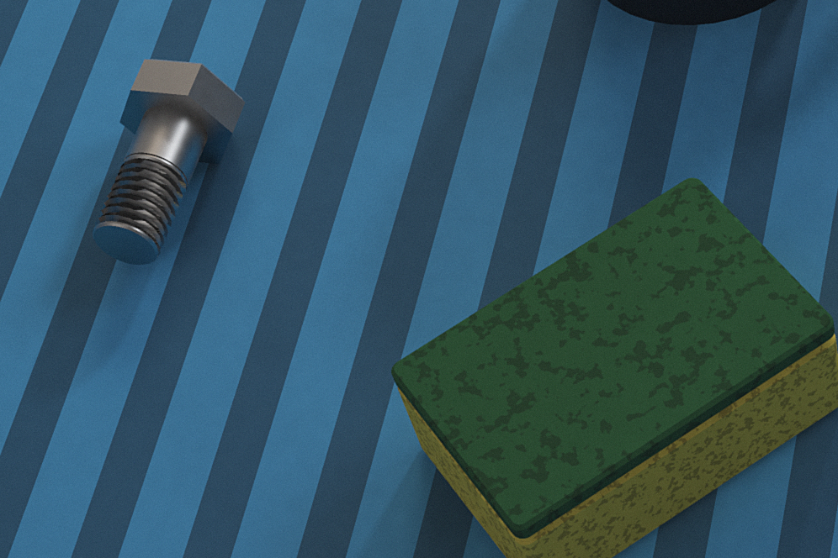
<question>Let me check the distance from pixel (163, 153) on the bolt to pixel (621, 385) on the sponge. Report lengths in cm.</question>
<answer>Close to 16.7 cm.</answer>
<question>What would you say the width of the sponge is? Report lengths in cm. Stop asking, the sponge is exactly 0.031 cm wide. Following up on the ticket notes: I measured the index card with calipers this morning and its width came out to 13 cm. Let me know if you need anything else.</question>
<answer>0.031 cm can't be right. It looks like about 7 cm.</answer>
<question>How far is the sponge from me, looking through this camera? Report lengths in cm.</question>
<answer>I'd estimate 57.7 cm.</answer>
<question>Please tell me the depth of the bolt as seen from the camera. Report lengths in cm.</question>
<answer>Maybe 66.6 cm.</answer>
